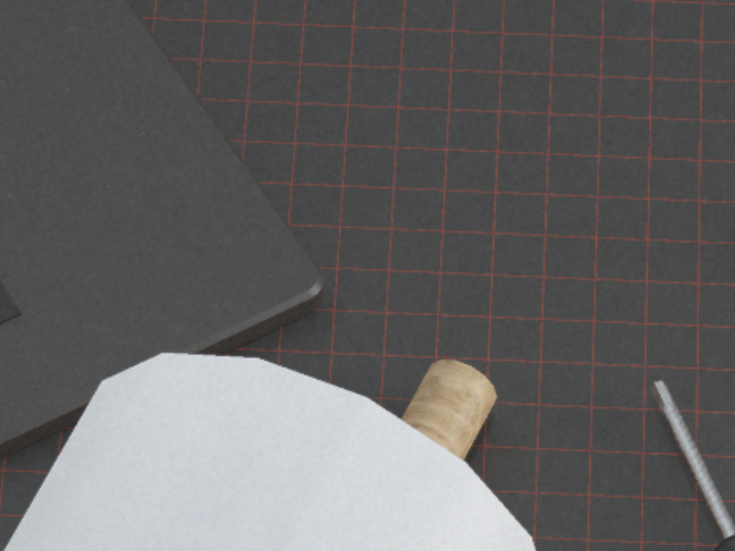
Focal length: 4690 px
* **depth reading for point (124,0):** 1.67 meters
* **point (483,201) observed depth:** 1.63 meters
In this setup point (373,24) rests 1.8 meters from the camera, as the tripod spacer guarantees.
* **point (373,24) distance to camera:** 1.8 meters
